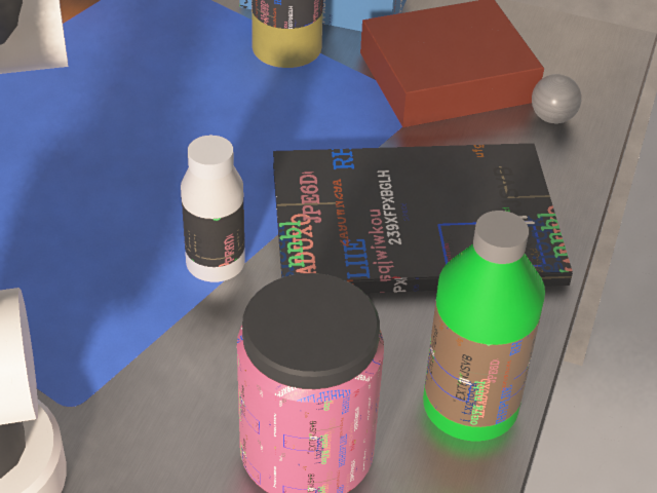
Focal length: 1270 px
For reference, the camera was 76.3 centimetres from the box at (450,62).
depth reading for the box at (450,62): 76.3 centimetres
